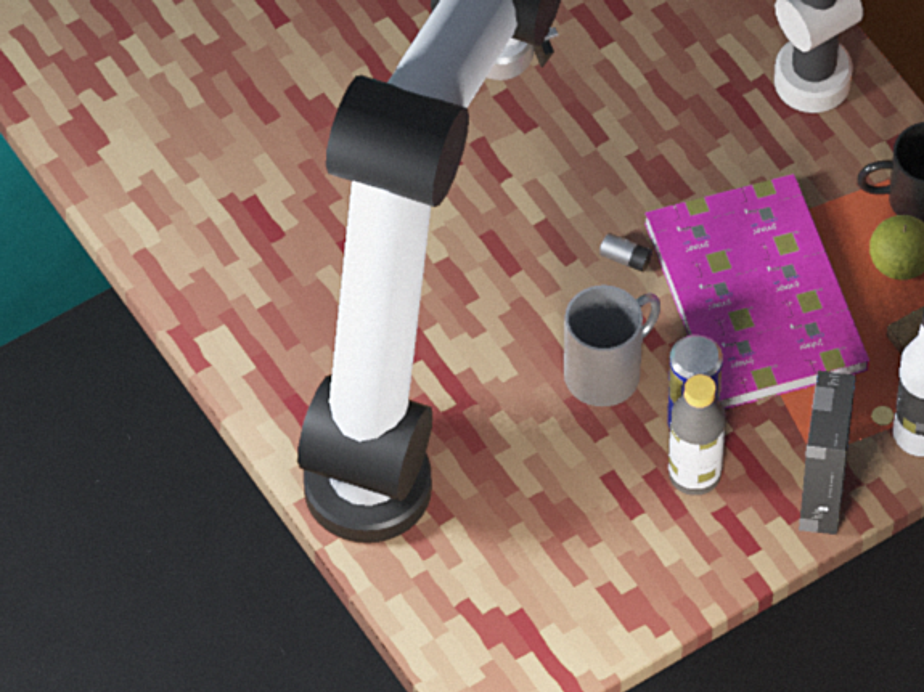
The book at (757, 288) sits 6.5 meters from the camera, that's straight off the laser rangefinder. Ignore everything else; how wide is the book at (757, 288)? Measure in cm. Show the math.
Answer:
Depth ≈ 650.0 cm (given)
Opposite edges: (682, 321), (828, 262)
Apparent size = sqrt((828 - 682)^2 + (321 - 262)^2) = 157 px
Focal length ≈ 5100 px
Physical size = depth * apparent size / focal length = 650.0 * 157 / 5100 = 20.0 cm
